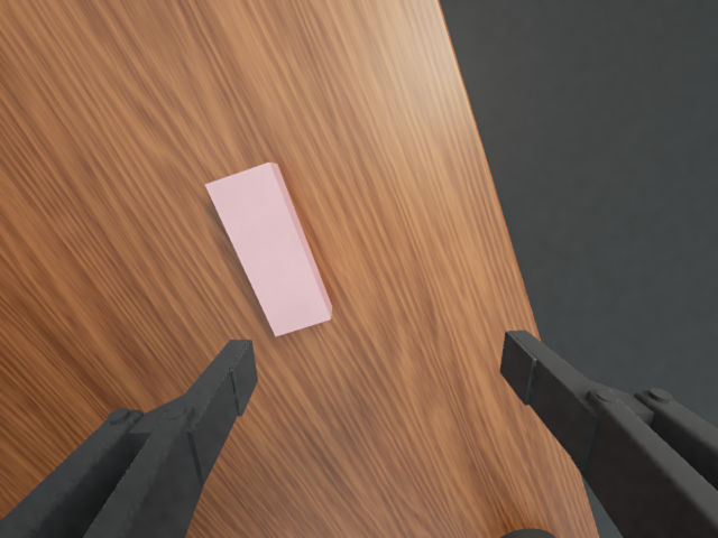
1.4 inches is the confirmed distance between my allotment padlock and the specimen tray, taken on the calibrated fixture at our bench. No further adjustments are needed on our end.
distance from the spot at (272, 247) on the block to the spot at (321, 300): 2.1 inches
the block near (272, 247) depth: 8.2 inches
